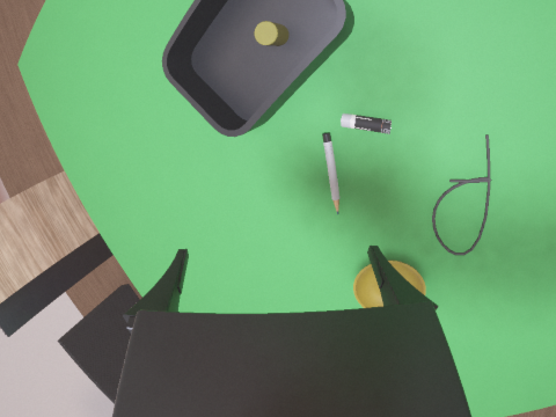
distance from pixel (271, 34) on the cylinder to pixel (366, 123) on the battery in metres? It's about 0.125 m.
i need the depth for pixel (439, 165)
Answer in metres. 0.288 m or so.
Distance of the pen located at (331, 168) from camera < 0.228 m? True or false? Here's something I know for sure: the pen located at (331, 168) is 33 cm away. false
